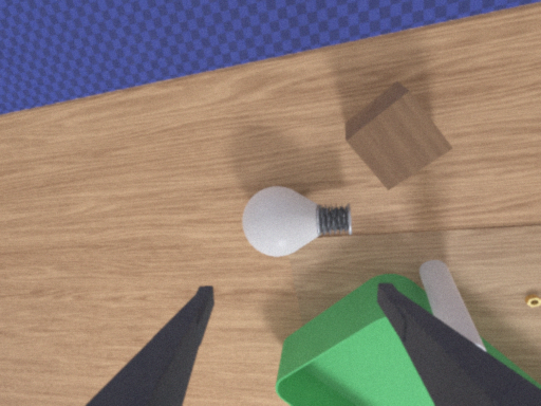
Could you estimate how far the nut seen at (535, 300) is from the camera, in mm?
279
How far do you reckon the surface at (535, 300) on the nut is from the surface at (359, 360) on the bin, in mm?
178
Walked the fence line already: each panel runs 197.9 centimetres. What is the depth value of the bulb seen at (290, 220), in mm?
234
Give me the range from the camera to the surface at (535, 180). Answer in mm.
235
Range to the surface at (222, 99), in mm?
252
